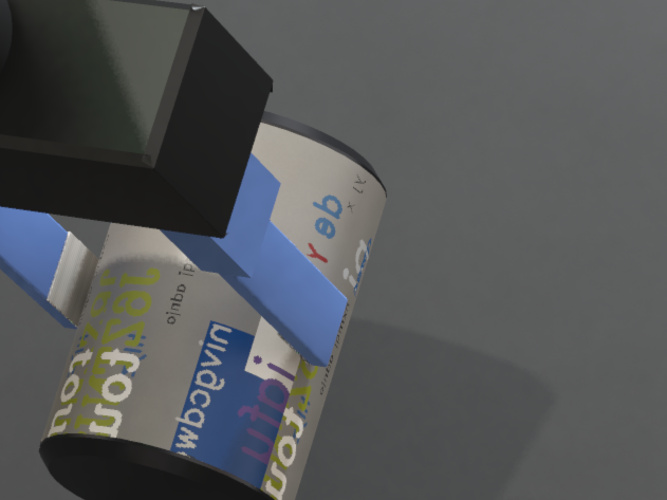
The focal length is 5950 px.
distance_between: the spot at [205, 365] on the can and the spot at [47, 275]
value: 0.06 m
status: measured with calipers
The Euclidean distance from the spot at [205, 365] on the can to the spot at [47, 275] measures 0.06 m.
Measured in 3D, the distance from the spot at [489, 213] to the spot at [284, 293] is 0.2 m.
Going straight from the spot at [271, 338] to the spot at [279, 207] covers 0.04 m.
